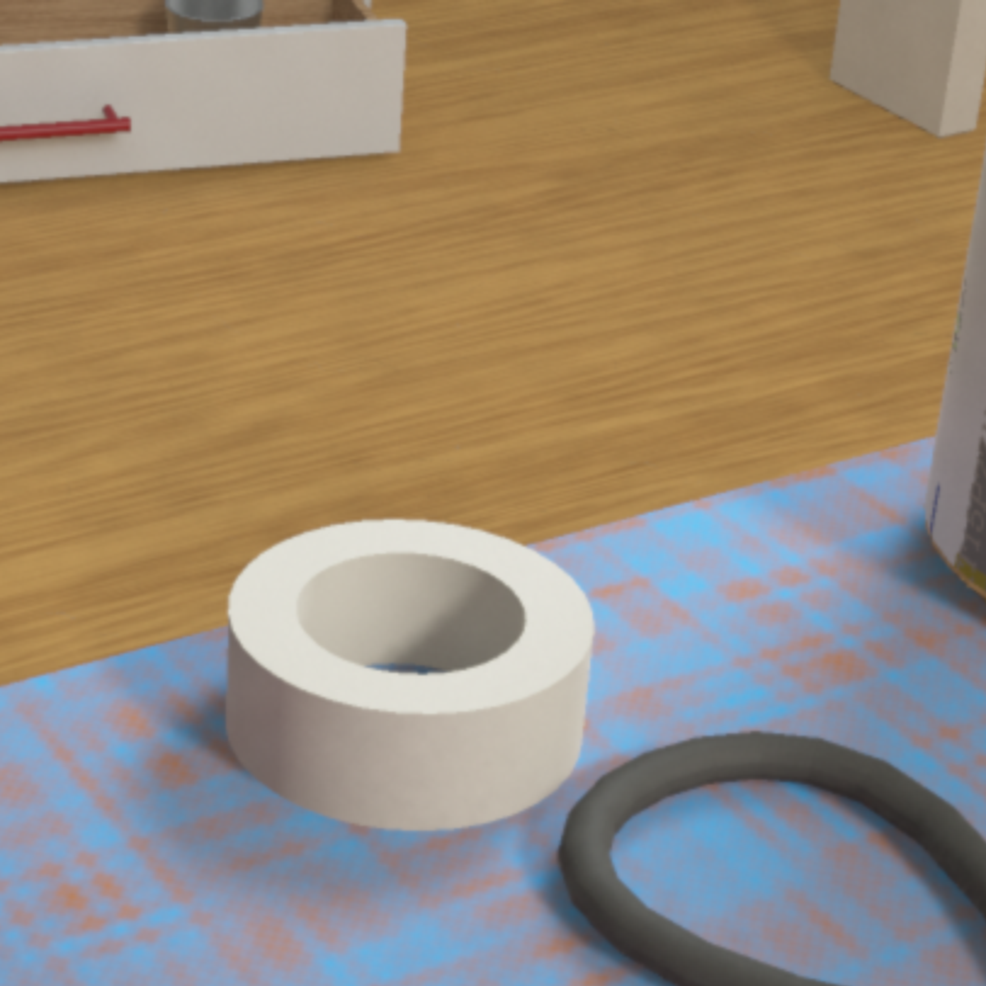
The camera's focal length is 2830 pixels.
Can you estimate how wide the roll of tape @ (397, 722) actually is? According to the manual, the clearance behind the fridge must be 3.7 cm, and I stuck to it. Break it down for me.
Depth ≈ 38.6 cm
Endpoints: (229, 669), (586, 681)
Span in pixels = √((586 − 229)² + (681 − 669)²) = 357 px
True span = depth × span in pixels / focal length = 38.6 × 357 / 2830 = 4.9 cm
